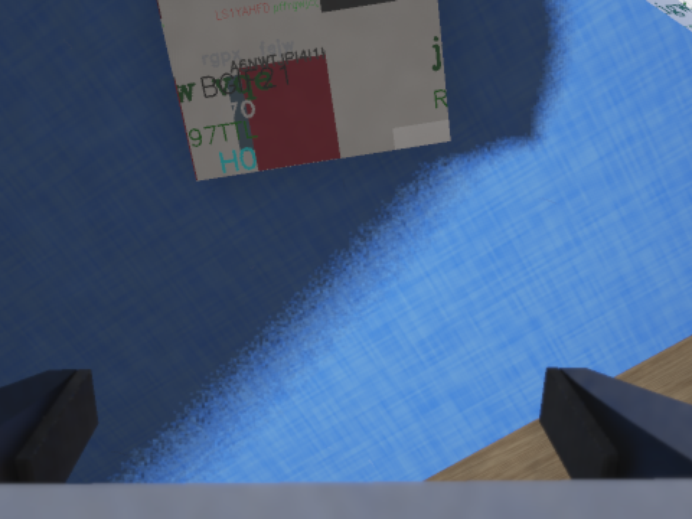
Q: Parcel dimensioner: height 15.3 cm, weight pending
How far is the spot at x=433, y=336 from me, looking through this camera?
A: about 42.8 cm
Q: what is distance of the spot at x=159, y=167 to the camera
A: about 38.1 cm
